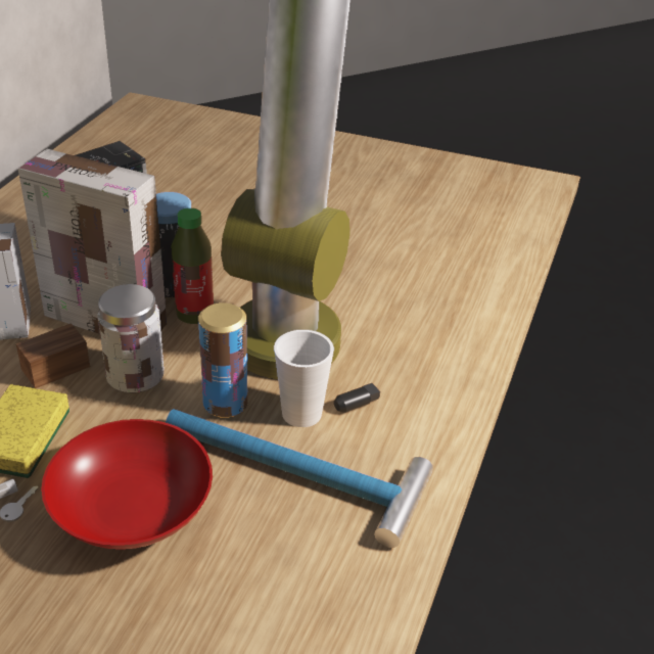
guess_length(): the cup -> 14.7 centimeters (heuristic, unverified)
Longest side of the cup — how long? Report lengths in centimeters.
11.1 centimeters.

